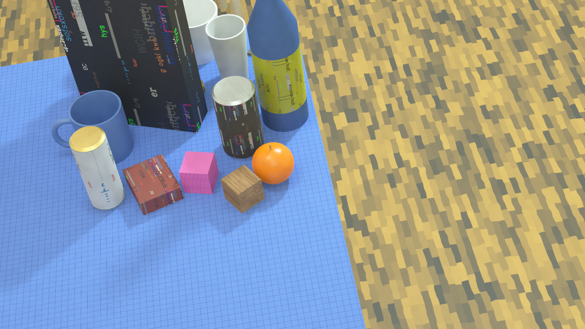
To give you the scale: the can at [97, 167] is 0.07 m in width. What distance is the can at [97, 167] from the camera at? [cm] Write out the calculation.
Physical size ~ 7.0 cm (your figure)
Edge pixels: (80, 173), (114, 162)
Apparent size = sqrt((114 - 80)**2 + (173 - 162)**2) = 36 px
Focal length ~ 990 px
Depth = focal length * physical size / apparent size = 990 * 7.0 / 36 = 192.5 cm
